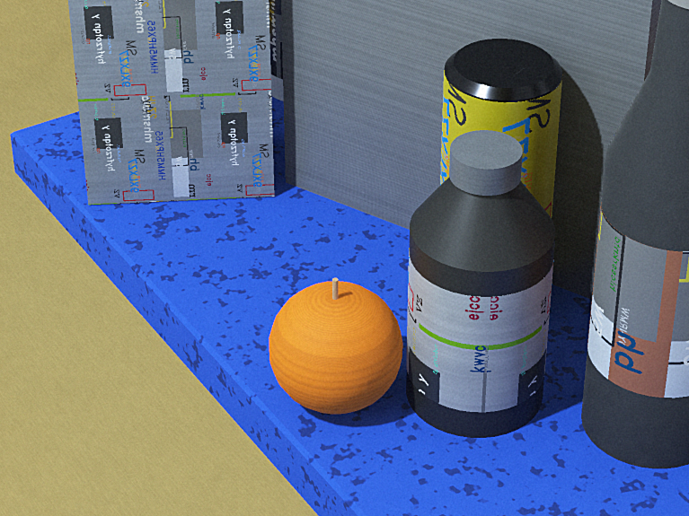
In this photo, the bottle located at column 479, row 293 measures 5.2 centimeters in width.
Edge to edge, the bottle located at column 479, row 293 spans 5.2 centimeters.
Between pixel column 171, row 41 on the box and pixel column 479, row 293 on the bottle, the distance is 19.9 centimeters.
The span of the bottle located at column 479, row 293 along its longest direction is 11.8 centimeters.
